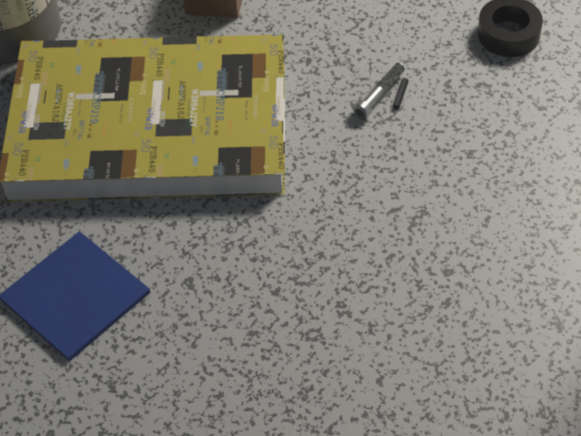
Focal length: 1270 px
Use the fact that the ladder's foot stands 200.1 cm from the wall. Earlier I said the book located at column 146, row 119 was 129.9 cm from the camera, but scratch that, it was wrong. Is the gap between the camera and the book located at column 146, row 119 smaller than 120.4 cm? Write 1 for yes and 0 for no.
1

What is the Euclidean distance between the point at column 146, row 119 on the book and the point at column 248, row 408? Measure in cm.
26.2 cm

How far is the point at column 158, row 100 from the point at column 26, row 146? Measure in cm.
11.1 cm

